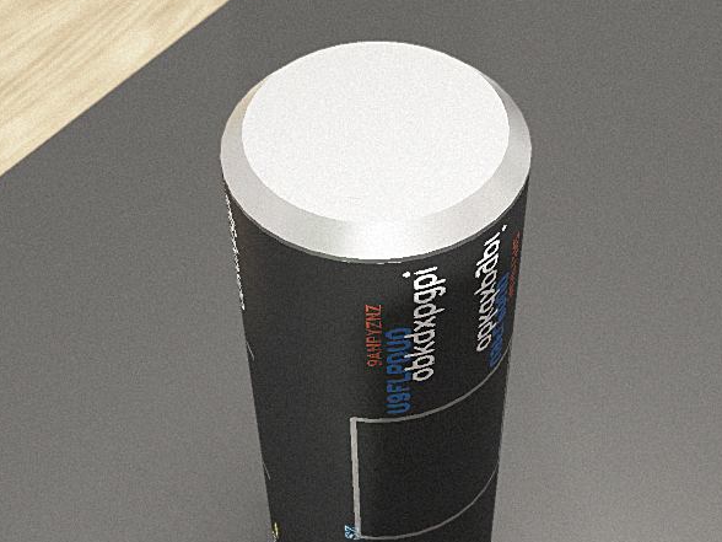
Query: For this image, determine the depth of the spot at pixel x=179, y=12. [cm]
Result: ~162.4 cm.
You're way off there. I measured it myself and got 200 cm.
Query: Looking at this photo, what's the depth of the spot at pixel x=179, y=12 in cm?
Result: 200 cm.
